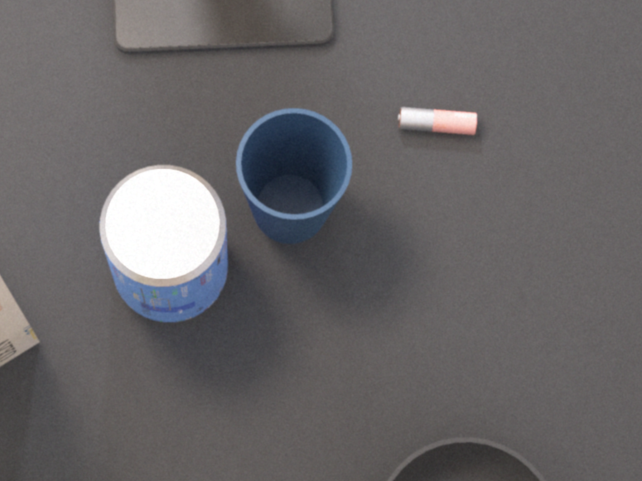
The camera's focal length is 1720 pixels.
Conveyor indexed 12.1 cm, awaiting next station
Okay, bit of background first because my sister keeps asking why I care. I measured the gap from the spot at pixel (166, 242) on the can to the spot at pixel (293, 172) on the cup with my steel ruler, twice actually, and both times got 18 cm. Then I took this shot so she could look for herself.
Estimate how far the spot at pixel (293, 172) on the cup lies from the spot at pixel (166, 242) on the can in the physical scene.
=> 18 cm
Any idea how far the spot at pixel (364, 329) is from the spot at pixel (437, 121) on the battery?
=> 17.7 cm
